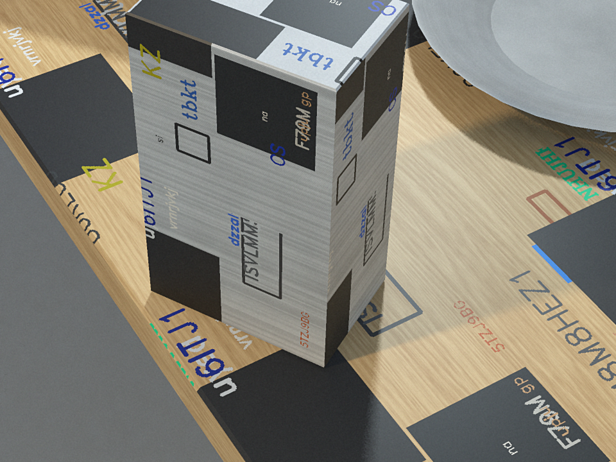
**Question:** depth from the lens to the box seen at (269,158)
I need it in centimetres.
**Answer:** 57

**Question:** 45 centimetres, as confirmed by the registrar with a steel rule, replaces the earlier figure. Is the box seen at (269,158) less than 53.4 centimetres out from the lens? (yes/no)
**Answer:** yes

